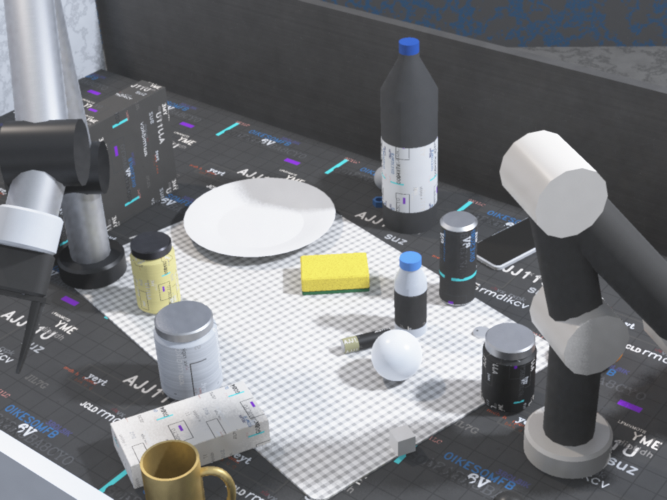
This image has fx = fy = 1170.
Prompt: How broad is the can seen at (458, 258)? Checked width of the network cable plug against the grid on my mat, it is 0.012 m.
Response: 0.05 m

